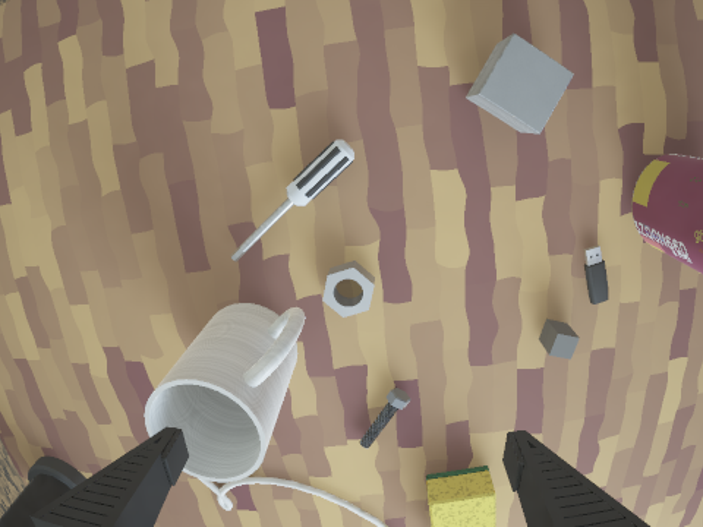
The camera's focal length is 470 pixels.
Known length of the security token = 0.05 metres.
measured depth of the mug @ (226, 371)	0.25 metres
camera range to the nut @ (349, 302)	0.33 metres
